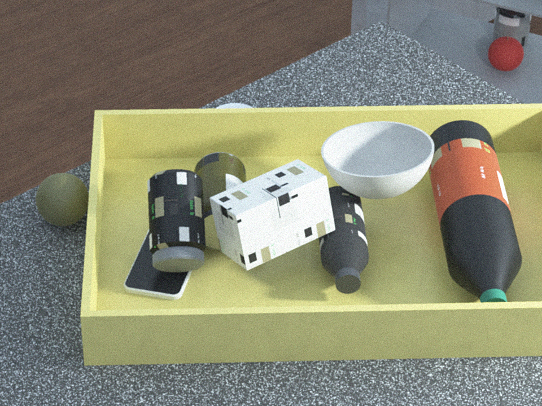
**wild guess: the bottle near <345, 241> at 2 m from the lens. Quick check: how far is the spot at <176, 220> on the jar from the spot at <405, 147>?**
roughly 0.33 m

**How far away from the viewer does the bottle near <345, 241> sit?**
roughly 1.98 m

